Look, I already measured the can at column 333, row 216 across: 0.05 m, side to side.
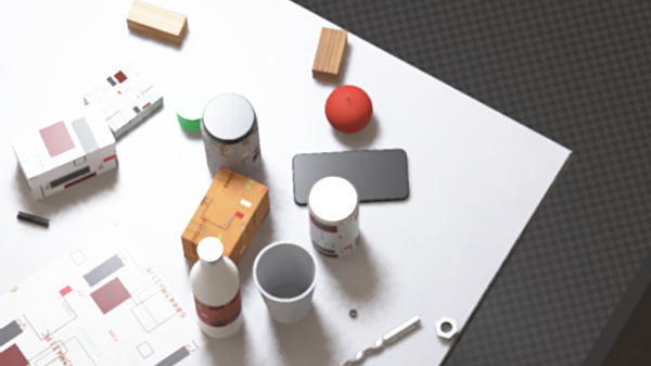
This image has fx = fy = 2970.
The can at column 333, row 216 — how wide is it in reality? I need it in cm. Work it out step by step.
Physical size = 5.0 cm (from the question)
So the width is 5.0 cm.
